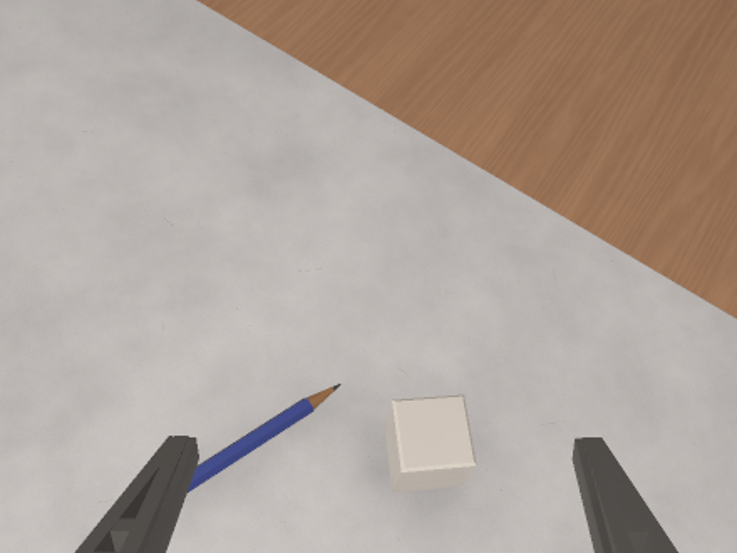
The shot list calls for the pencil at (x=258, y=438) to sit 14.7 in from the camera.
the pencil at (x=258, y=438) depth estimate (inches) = 16.3
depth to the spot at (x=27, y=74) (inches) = 20.7
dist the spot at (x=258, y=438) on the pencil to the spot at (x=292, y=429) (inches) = 0.8
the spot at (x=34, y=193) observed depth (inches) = 19
